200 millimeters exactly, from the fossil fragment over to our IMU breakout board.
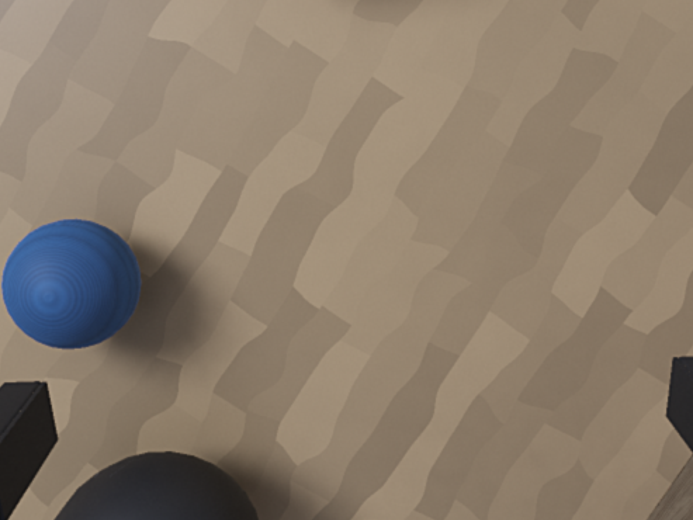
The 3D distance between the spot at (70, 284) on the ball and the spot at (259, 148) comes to 73 millimeters.
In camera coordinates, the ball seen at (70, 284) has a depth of 208 millimeters.
